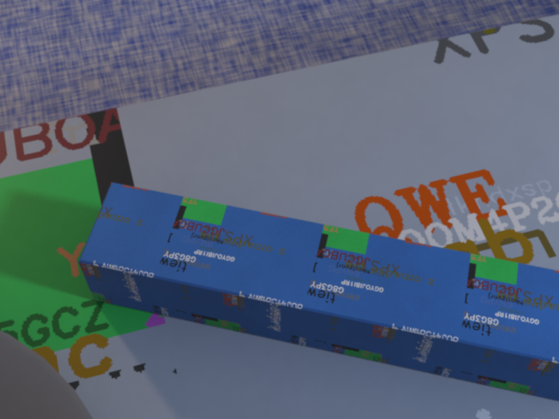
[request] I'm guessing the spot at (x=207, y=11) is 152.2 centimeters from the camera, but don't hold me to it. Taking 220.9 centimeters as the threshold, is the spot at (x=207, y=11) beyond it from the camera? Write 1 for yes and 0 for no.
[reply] 0
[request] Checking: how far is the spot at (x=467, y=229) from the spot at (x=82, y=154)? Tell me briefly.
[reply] 19 centimeters
